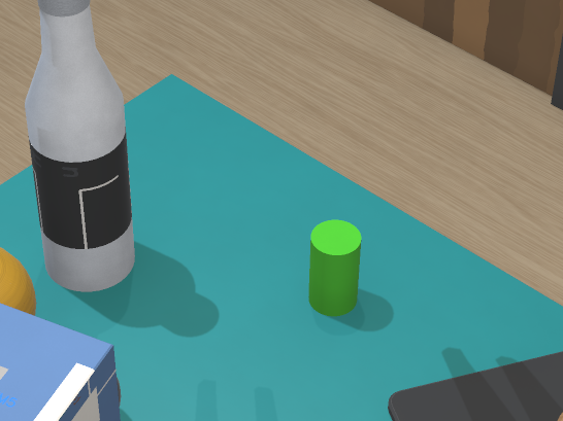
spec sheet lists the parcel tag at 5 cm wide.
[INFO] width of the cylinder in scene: 3.1 cm
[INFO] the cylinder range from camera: 97.8 cm
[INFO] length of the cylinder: 6.4 cm
